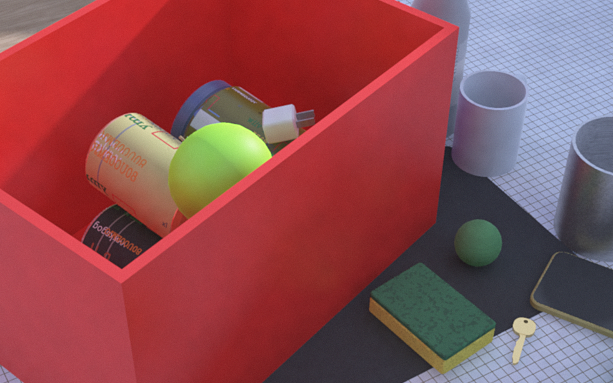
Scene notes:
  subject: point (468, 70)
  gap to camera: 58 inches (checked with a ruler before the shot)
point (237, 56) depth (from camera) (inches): 51
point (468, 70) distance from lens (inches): 58
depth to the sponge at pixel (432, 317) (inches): 43
